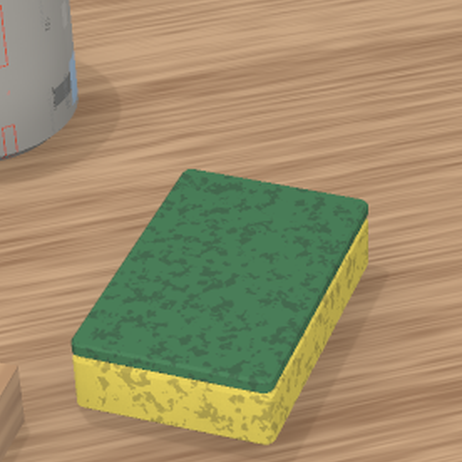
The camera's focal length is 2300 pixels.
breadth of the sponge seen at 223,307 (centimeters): 7.7
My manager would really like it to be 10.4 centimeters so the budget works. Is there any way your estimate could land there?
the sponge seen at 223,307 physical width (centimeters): 7.7
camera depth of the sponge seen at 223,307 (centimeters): 79.8
